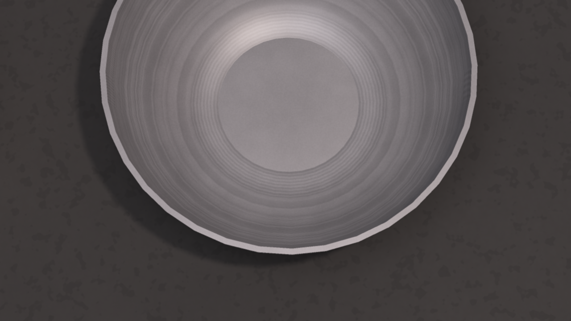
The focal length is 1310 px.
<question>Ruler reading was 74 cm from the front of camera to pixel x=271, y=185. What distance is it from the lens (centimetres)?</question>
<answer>74</answer>
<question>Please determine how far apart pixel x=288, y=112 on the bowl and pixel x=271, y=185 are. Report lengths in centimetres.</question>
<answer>4</answer>
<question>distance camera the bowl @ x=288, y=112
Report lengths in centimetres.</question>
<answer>75</answer>
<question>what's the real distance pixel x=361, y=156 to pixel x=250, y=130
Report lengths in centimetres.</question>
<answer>6</answer>
